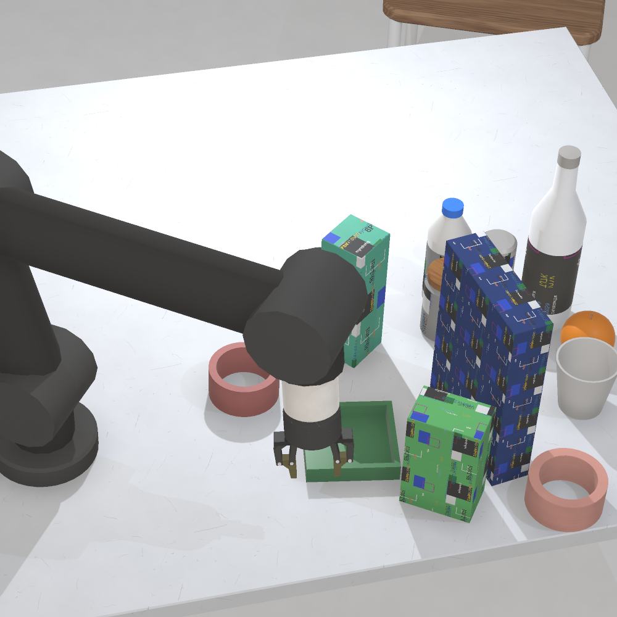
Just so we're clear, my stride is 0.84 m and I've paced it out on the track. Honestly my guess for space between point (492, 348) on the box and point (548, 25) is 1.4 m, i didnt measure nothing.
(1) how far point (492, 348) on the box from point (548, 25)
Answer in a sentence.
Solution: It comes to 1.5 m.
